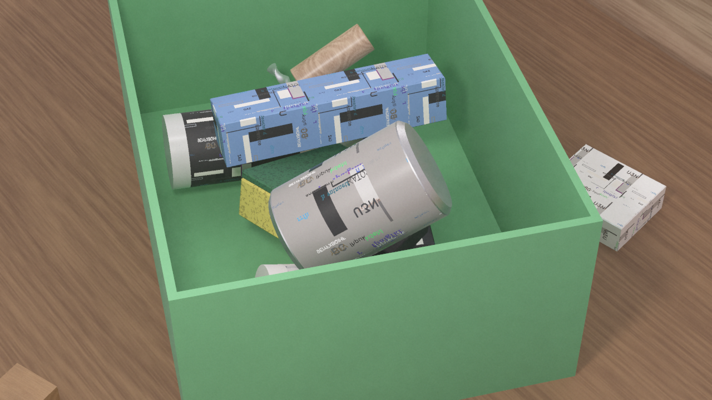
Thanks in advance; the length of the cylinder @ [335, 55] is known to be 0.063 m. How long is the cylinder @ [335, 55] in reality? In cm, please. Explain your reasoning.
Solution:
Real span = 6.3 cm, as given
No estimate is needed, so the answer is 6.3 cm.
